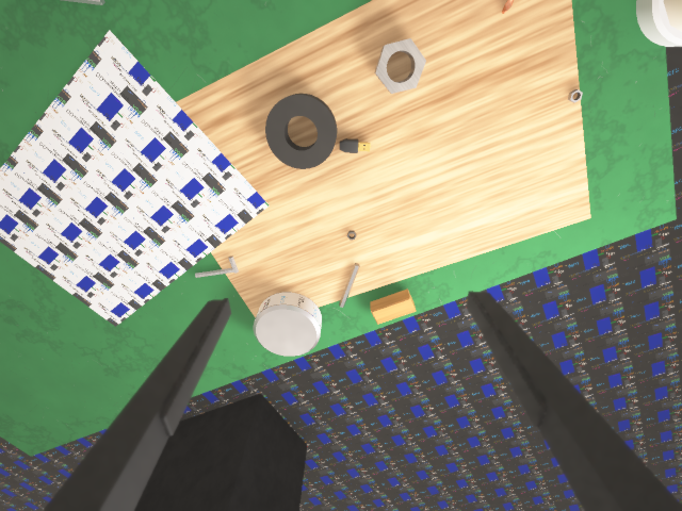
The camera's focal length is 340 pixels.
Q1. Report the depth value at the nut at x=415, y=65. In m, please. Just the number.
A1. 0.298

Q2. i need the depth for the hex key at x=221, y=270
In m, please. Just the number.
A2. 0.424

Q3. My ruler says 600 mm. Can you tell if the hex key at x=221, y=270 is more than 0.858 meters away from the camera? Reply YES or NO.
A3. NO

